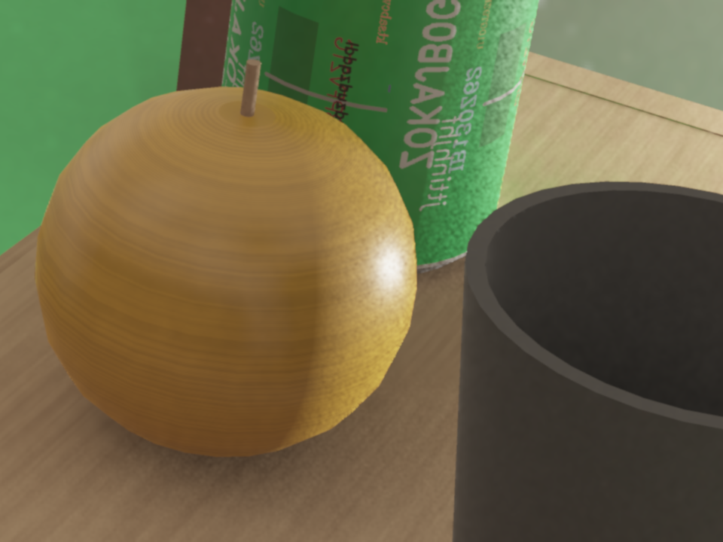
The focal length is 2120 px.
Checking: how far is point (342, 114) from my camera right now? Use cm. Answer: Around 44.4cm.
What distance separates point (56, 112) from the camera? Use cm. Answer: Approximately 333.9cm.
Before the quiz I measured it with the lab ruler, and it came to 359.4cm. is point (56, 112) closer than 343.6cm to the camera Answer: No
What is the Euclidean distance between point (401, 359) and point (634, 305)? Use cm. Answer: It comes to 10.8cm.
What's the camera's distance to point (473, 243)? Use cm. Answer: It's 34.1cm away.
